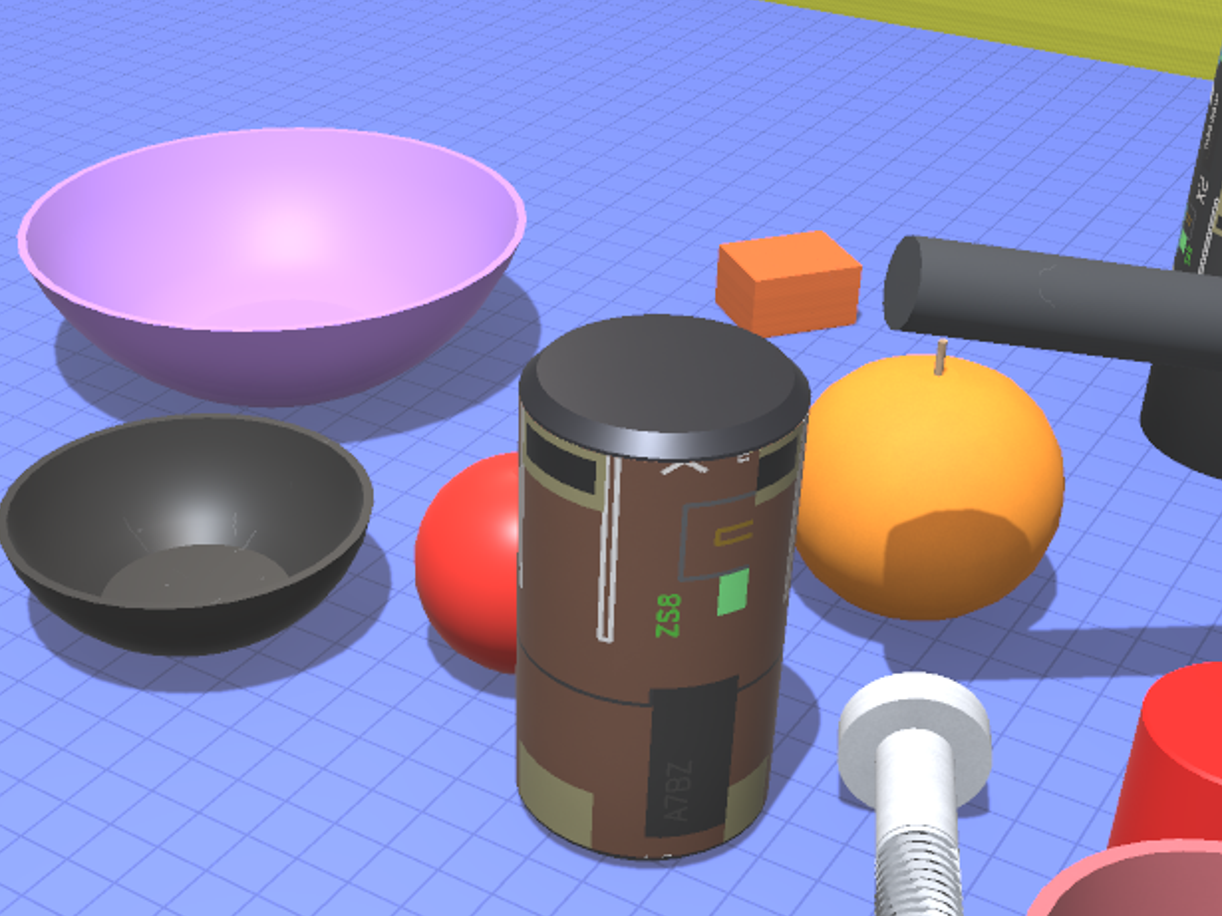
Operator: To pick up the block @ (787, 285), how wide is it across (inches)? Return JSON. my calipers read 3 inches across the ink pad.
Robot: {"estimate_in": 1.5}
